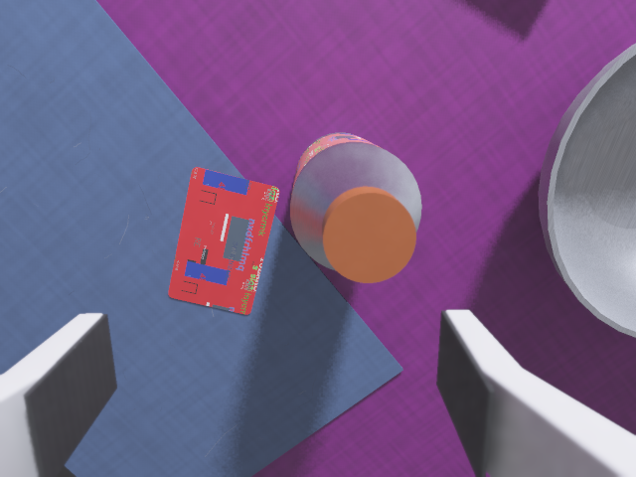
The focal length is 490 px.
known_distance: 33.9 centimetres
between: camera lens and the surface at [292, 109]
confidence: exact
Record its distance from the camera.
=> 33.9 centimetres
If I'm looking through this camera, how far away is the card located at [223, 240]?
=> 35.7 centimetres
